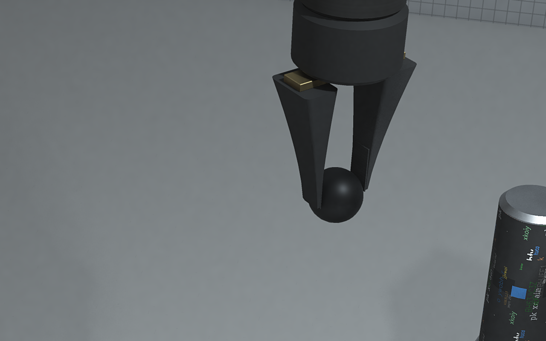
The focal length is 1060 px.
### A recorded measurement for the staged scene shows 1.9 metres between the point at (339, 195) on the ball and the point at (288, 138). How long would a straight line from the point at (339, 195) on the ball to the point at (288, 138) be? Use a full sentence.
The point at (339, 195) on the ball and the point at (288, 138) are 1.9 metres apart.

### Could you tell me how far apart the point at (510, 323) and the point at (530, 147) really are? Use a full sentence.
The direct distance between the point at (510, 323) and the point at (530, 147) works out to 1.959 metres.

